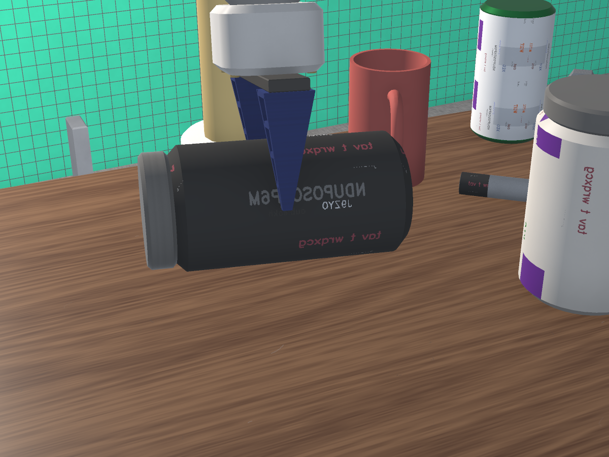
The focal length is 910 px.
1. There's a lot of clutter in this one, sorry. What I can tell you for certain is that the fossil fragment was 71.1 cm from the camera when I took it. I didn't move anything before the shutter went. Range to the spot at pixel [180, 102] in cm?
298.9 centimetres
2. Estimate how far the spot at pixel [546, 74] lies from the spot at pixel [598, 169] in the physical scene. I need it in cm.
31.4 centimetres
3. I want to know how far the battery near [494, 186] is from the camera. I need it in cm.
72.2 centimetres
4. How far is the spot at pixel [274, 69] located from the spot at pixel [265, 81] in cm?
1.6 centimetres
